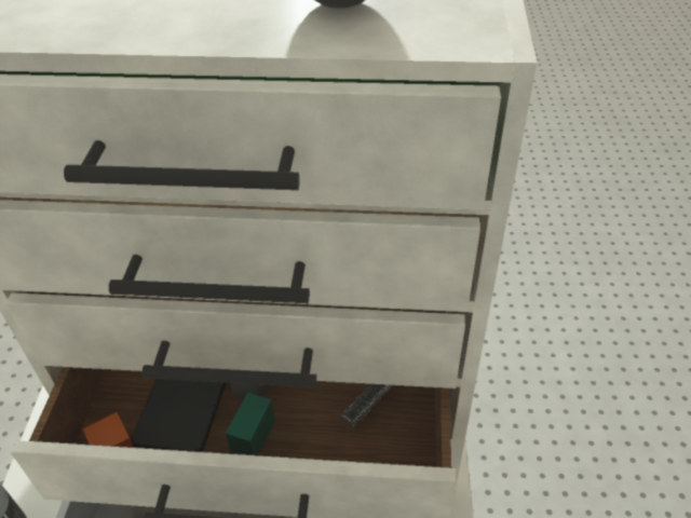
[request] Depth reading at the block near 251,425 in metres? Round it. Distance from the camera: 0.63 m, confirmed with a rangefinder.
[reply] 0.63 m
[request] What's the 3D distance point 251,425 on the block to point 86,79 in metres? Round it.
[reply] about 0.35 m
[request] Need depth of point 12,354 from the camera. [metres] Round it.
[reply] about 1.82 m
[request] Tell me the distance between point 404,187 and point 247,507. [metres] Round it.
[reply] about 0.34 m
